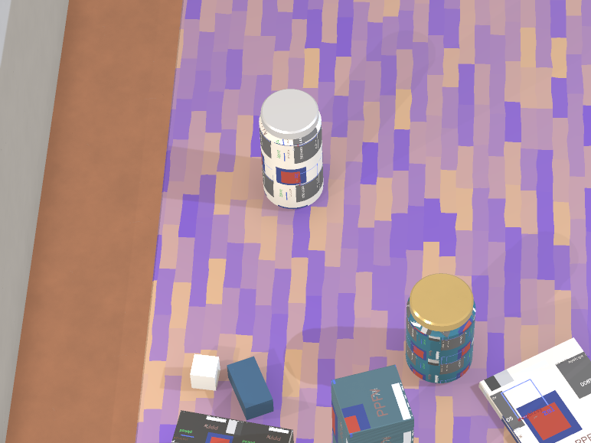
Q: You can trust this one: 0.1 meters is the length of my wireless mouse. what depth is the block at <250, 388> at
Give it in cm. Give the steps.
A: Physical span ≈ 6.9 cm
Edges: (238, 361), (262, 415)
Apparent span = √((262 - 238)² + (415 - 361)²) = 59 px
Focal length ≈ 2240 px
Depth = focal length · physical span / apparent span = 2240 · 6.9 / 59 = 262.0 cm
